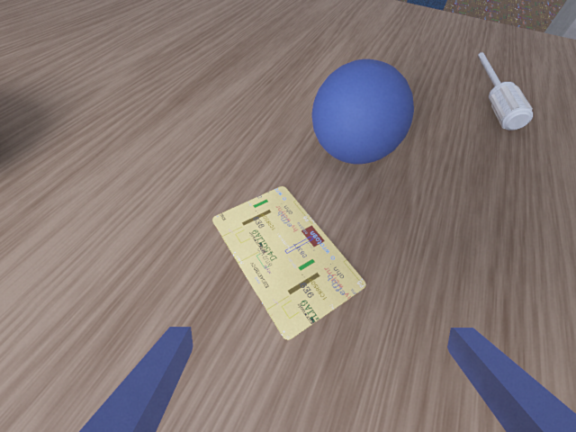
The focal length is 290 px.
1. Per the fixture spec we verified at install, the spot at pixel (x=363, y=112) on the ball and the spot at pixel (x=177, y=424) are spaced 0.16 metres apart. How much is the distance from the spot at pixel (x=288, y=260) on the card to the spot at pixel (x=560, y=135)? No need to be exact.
approx. 0.25 metres
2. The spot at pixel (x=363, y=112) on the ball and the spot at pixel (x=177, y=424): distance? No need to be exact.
0.16 metres
